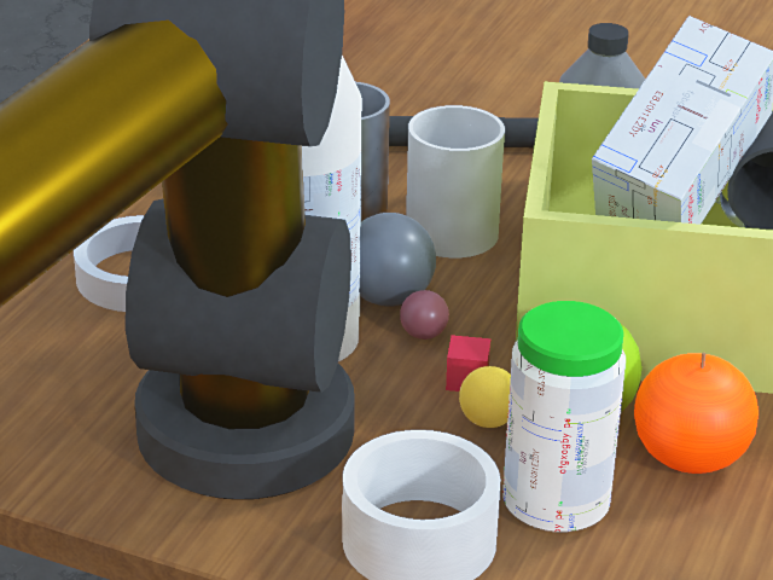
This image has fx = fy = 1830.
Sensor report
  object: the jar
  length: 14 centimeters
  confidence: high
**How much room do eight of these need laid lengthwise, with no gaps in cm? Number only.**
112

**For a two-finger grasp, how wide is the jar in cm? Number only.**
6.4

